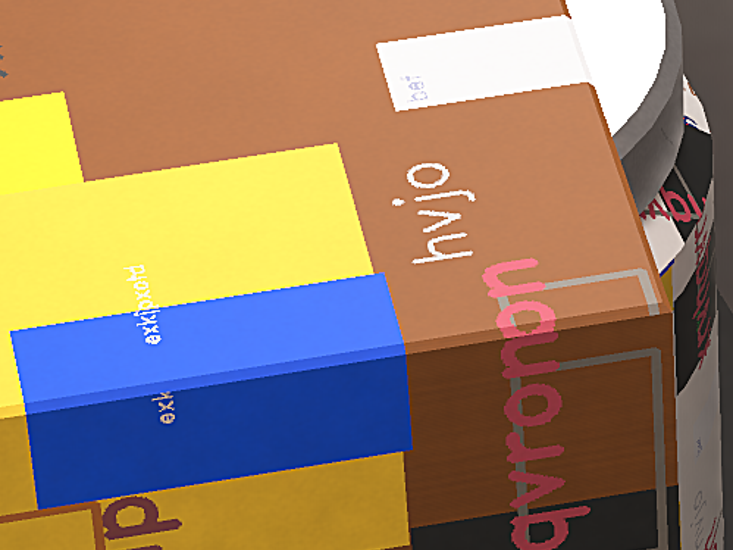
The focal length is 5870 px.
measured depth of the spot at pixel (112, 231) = 59.9 cm
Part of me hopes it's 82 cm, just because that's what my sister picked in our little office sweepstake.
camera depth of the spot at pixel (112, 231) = 59.9 cm
